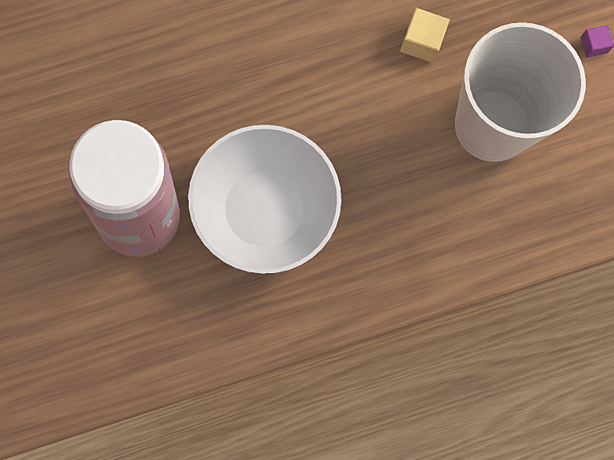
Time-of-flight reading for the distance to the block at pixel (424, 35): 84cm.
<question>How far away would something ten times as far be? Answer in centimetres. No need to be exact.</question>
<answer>840</answer>
